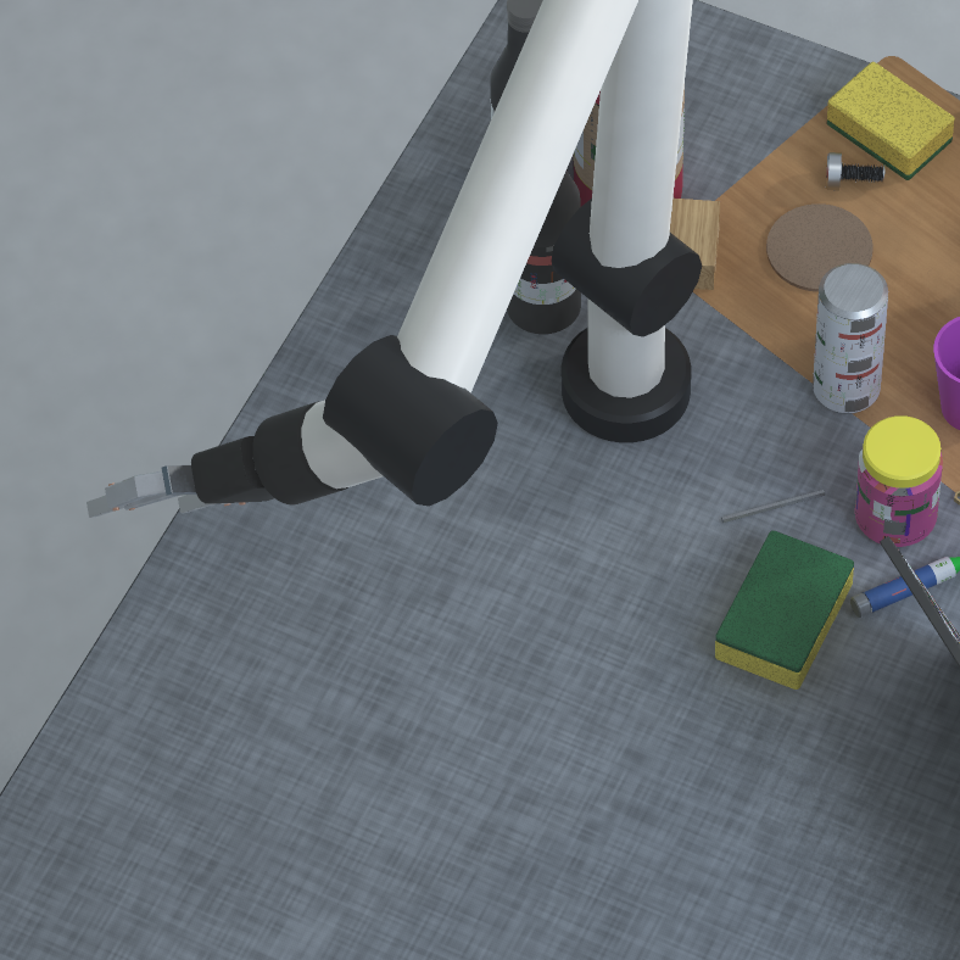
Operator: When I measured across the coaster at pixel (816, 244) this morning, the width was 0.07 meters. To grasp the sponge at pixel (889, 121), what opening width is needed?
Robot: 0.05 meters.
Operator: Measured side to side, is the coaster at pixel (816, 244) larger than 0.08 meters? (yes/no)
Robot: No.
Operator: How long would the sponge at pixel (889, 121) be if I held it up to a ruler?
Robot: 0.08 meters.
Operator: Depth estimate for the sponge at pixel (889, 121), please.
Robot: 3.15 meters.
